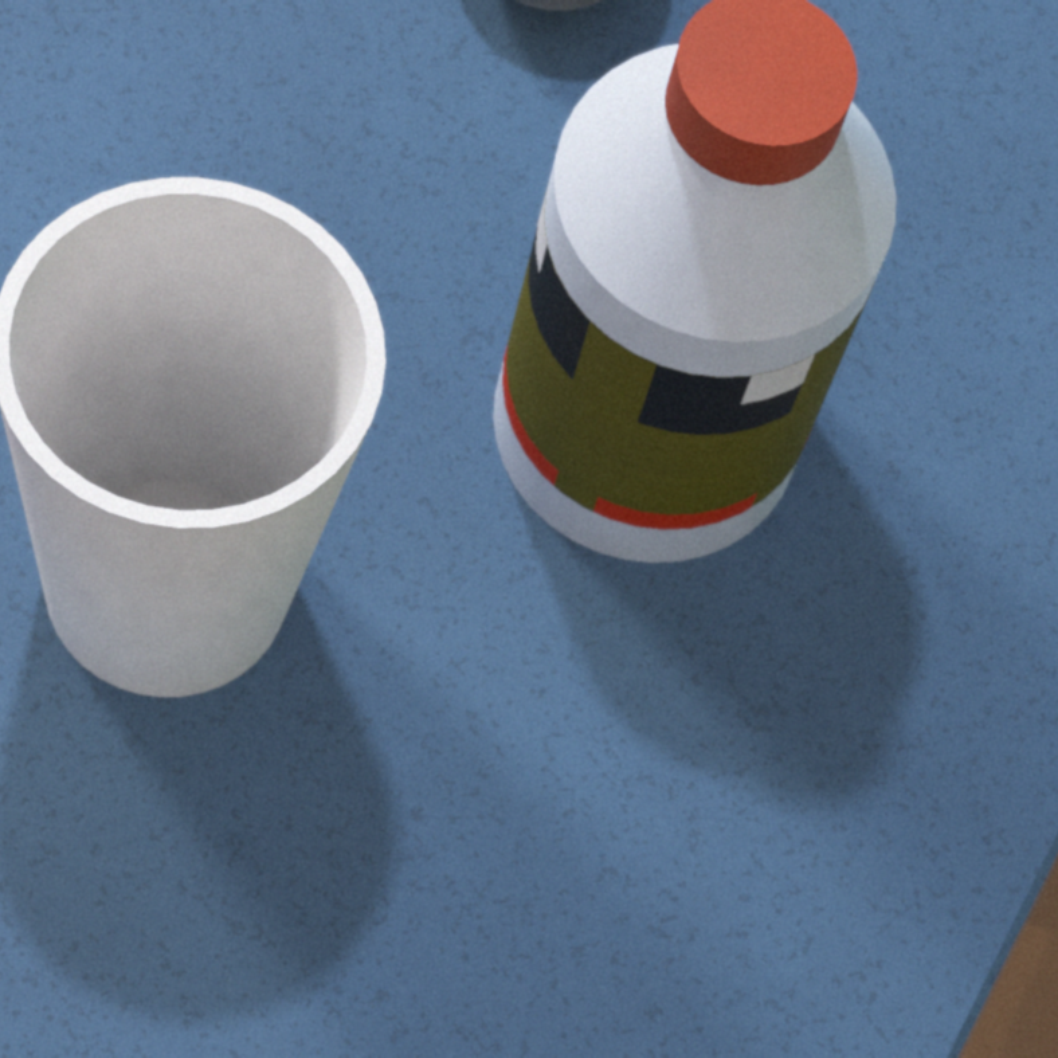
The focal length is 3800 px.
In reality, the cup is 2.4 inches wide.
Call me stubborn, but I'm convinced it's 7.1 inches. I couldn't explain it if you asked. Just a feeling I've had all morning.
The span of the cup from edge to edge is 2.4 inches.
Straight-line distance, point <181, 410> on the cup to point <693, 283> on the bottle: 4.3 inches.
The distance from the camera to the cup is 27.6 inches.
